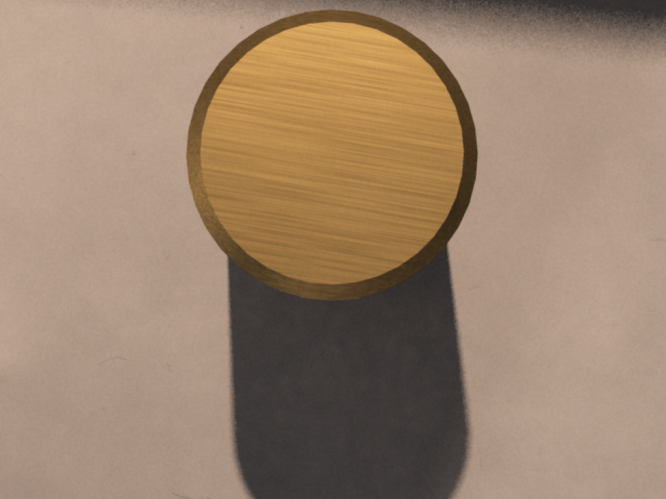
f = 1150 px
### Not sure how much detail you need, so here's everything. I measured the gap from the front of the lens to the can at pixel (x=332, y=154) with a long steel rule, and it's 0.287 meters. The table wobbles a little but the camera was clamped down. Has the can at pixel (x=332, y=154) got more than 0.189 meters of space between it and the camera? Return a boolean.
true

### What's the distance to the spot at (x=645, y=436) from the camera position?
0.395 meters

